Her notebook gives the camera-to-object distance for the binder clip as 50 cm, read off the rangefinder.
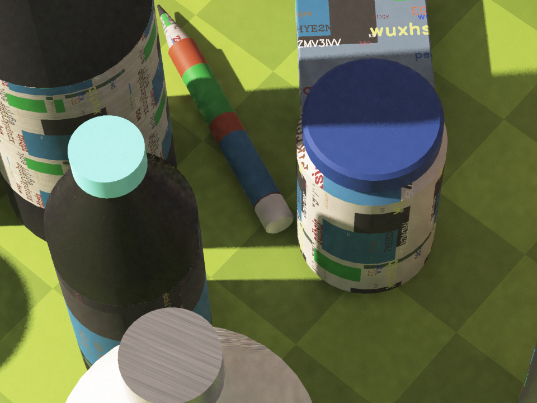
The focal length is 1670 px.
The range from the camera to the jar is 72.4 cm.
